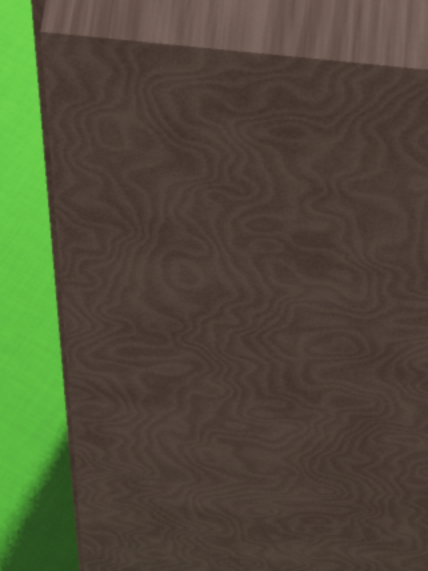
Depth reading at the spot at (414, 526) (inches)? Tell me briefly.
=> Somewhere near 25 inches.
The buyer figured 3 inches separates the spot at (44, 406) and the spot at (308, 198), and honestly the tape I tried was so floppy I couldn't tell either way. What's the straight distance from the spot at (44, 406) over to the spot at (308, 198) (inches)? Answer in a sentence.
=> I get 24 inches.
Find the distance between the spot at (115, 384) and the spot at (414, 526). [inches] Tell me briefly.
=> 5 inches
